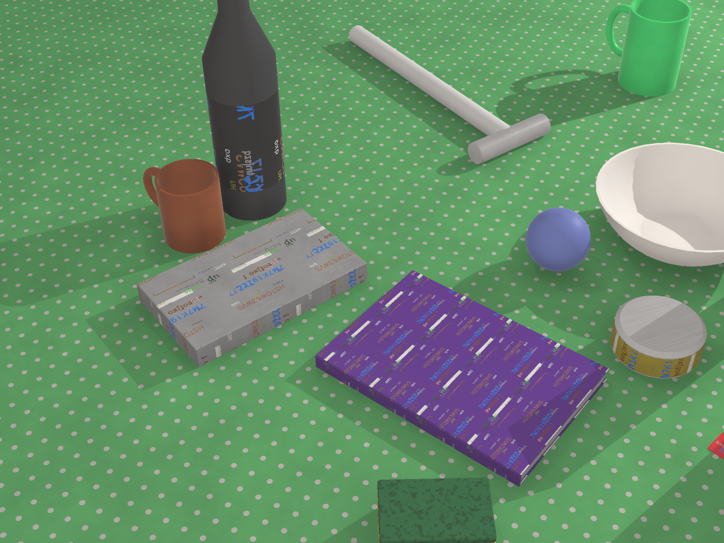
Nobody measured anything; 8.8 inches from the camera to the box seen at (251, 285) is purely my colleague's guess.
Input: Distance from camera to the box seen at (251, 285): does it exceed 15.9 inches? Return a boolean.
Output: True
